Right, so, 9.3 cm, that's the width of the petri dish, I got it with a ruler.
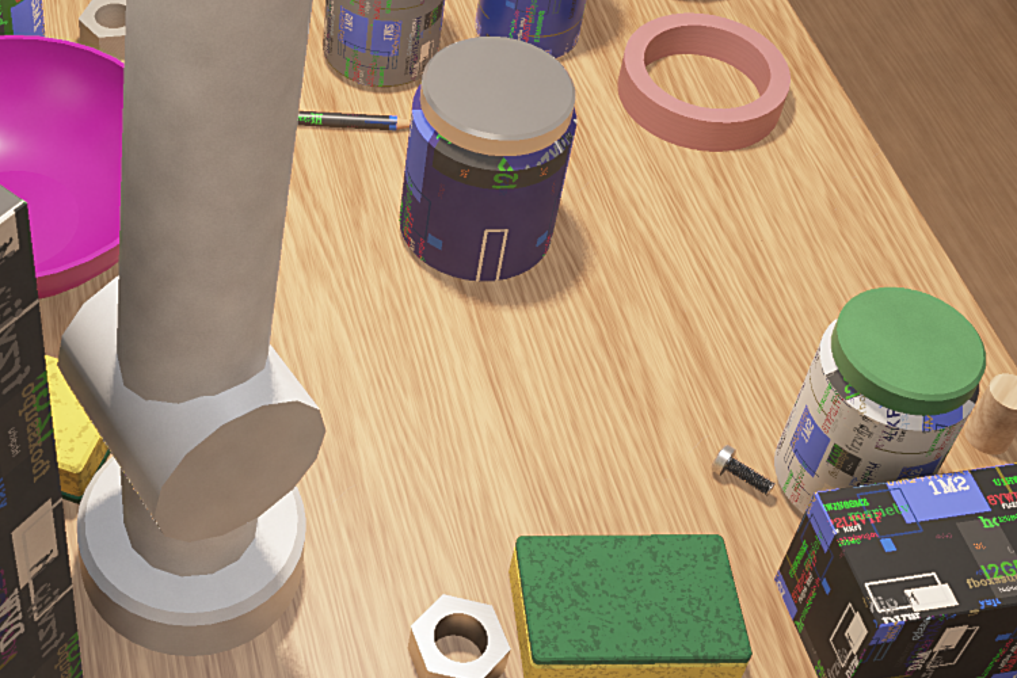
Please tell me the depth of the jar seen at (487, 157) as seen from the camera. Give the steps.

True span ≈ 8.2 cm
Endpoints: (406, 149), (565, 168)
Span in pixels = √((565 − 406)² + (168 − 149)²) = 160 px
Focal length ≈ 1640 px
Distance from the camera = focal length × true span ÷ span in pixels = 1640 × 8.2 ÷ 160 = 84.0 cm
